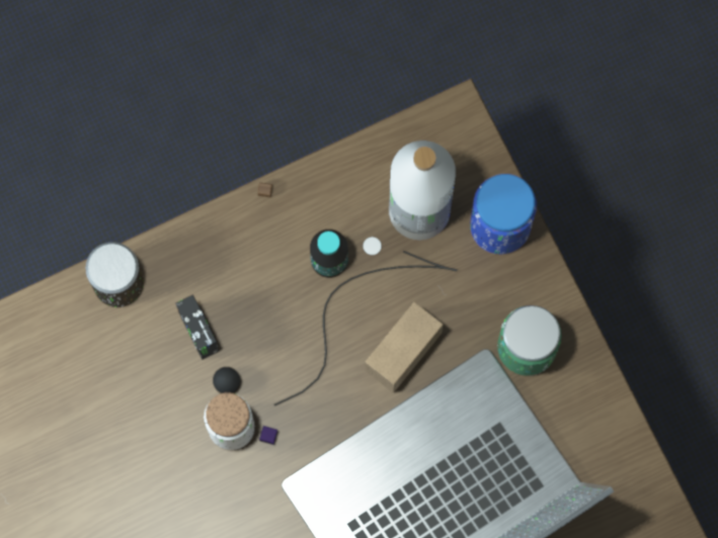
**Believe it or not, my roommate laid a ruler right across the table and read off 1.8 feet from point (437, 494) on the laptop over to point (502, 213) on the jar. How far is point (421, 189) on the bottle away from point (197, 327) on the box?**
1.7 feet

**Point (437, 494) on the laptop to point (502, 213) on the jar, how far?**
1.8 feet

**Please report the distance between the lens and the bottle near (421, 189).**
15.9 feet

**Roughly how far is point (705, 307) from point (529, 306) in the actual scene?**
4.1 feet

